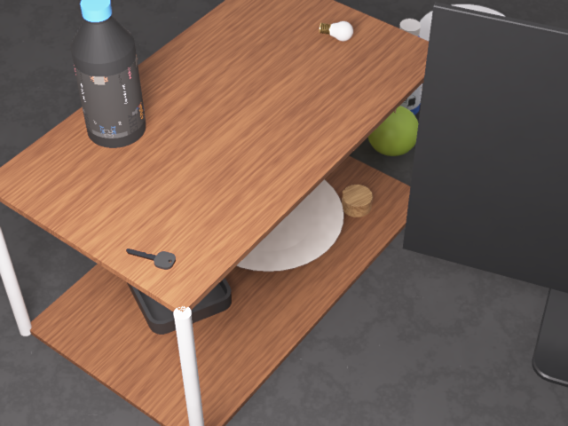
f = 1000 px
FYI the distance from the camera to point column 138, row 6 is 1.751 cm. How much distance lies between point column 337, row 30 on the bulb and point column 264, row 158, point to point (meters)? Roughly 0.225 m.
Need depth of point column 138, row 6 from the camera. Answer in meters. I think there's been a mix-up: it looks like 1.751 m, not 1.751 cm.
